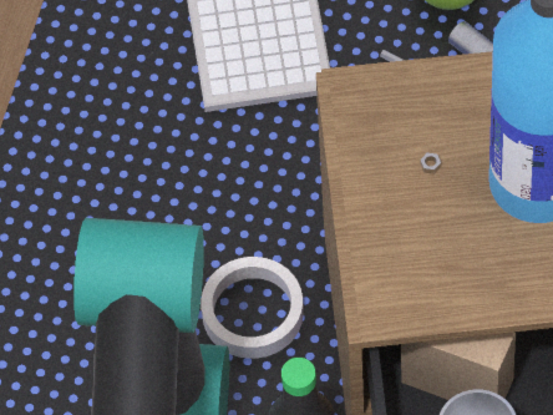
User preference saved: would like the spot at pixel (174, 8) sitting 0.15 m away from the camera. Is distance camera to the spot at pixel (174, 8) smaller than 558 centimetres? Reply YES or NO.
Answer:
YES
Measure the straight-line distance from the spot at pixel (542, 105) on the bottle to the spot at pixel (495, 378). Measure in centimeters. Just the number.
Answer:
30
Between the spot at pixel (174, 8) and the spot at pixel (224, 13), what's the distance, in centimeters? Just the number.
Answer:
6
